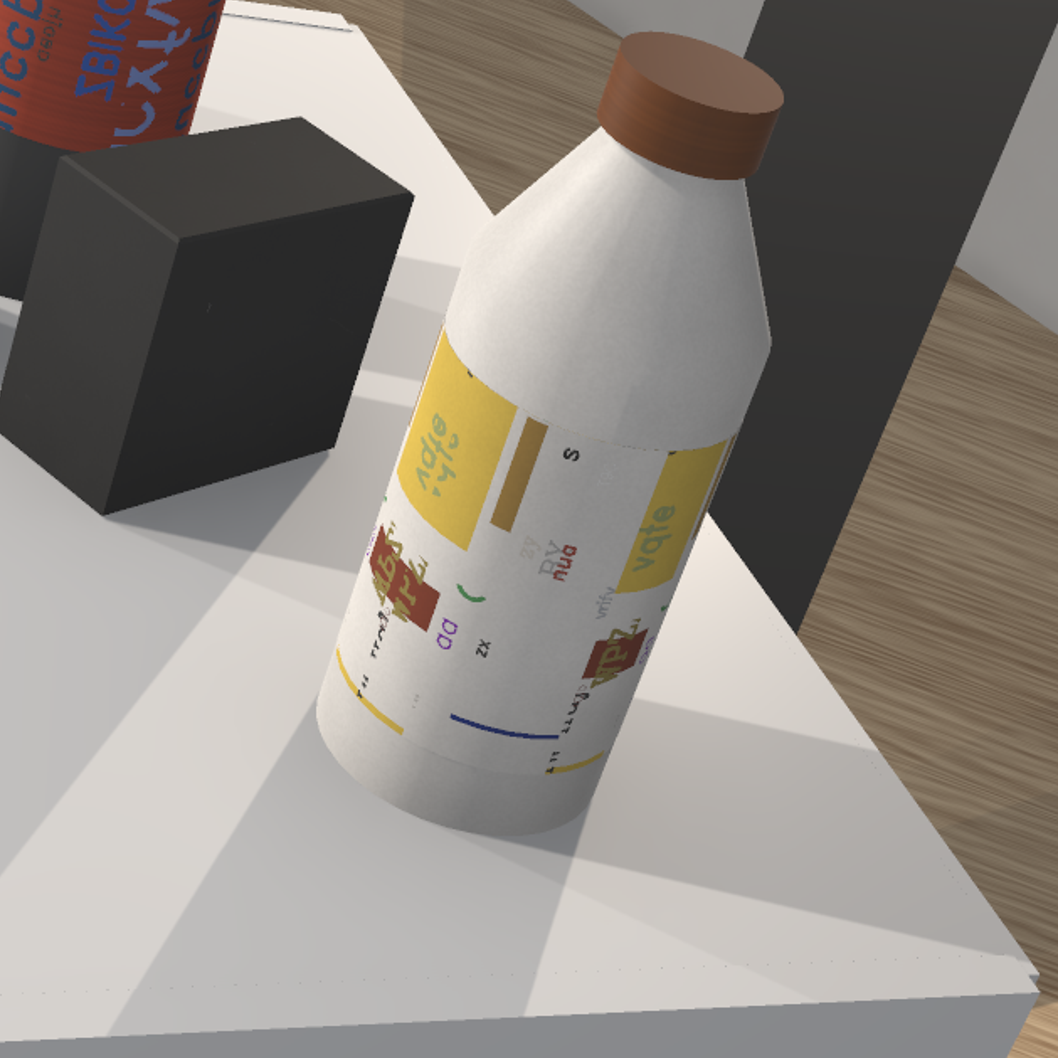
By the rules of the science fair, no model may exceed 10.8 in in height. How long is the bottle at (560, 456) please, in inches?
6.1
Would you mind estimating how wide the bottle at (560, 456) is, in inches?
2.2
